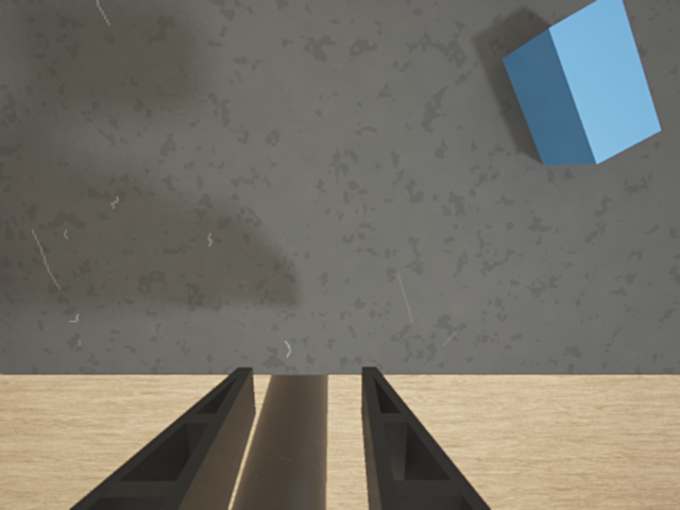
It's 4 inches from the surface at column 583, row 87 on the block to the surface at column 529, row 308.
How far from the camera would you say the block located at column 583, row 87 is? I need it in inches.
around 4.7 inches
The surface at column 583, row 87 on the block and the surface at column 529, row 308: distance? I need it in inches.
4 inches
